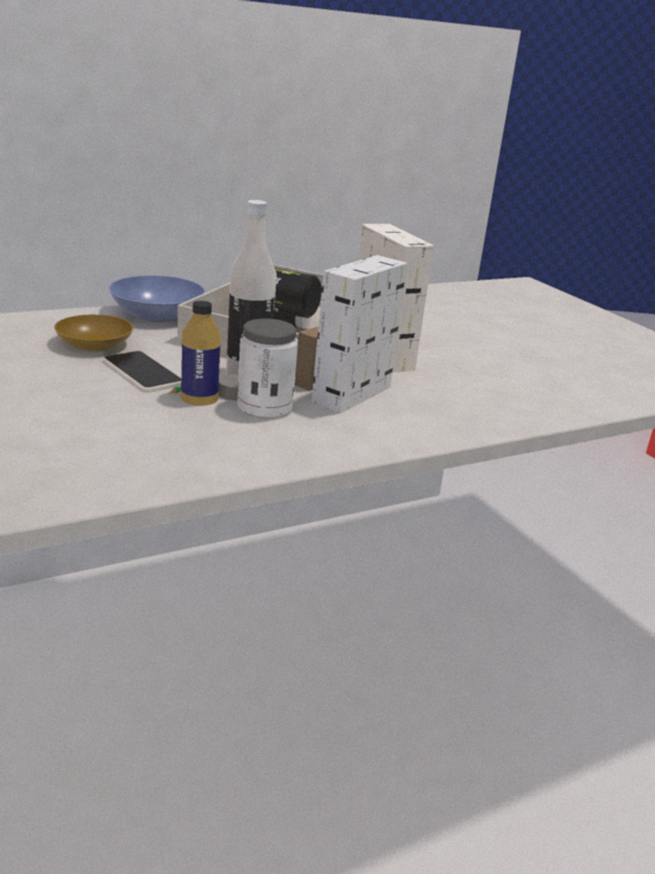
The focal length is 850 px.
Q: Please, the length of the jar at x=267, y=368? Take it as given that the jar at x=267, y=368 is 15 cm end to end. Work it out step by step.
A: Physical size ≈ 15.0 cm (given)
So the length is 15.0 cm.
